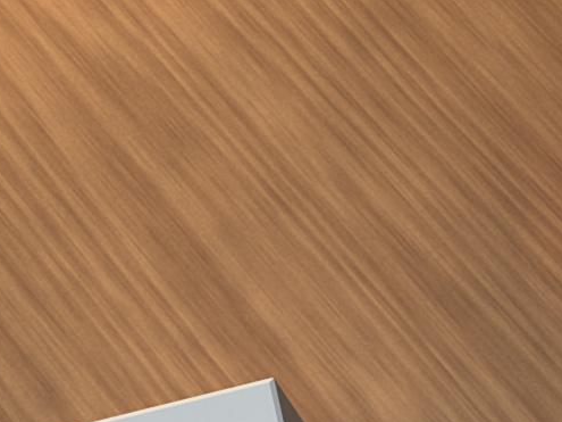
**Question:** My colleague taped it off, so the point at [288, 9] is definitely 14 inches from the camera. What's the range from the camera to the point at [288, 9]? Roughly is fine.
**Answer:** 14 inches.

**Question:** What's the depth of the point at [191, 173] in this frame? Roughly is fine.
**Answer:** 14 inches.

